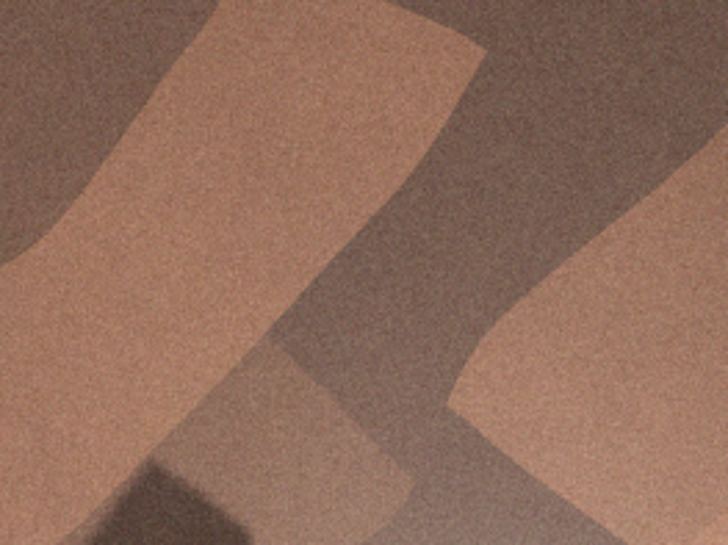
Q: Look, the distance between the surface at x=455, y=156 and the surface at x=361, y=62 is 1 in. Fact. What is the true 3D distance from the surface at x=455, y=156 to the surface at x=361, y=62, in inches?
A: 1 in
